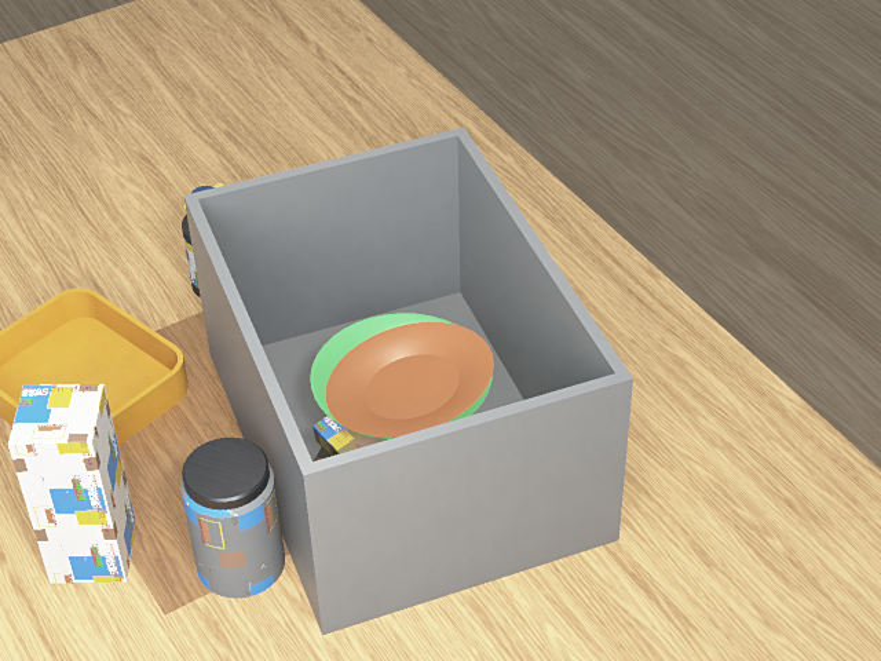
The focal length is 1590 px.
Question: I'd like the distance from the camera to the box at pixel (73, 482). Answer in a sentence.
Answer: That's 4.6 feet.

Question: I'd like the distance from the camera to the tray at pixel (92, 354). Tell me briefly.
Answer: Depth: 5.7 feet.

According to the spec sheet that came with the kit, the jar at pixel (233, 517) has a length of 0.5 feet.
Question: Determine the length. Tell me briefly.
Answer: 0.5 feet.

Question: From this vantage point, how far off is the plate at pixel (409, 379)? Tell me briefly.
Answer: 5.1 feet.

